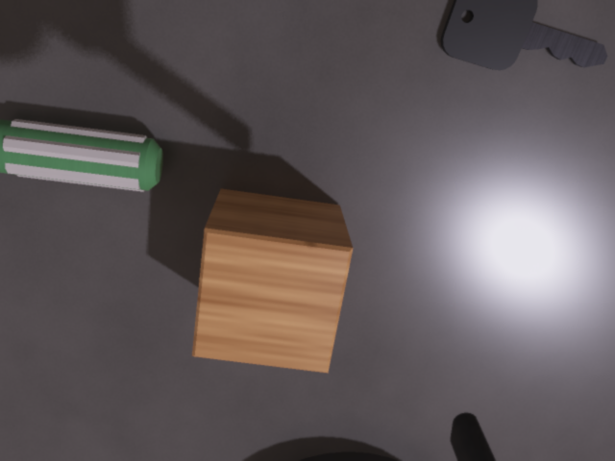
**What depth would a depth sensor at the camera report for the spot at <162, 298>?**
0.217 metres

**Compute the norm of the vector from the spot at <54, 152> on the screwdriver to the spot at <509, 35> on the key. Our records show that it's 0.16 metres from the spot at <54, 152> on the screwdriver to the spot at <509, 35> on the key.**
0.16 metres

